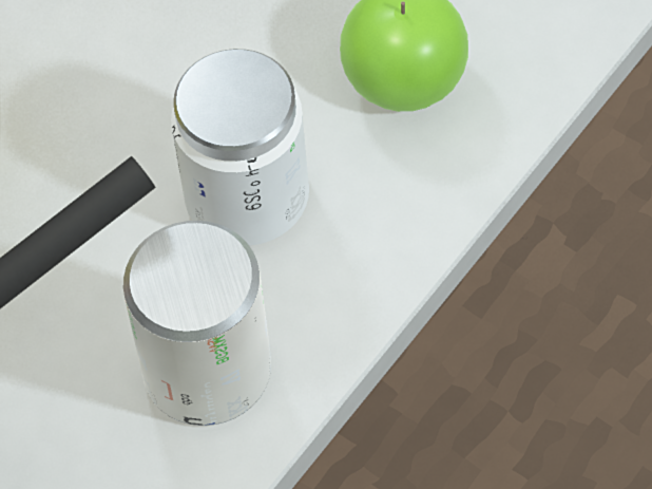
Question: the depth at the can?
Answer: approx. 1.27m

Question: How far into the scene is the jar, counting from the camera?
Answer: approx. 1.34m

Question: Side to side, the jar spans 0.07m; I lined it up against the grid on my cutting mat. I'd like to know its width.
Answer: 0.07m

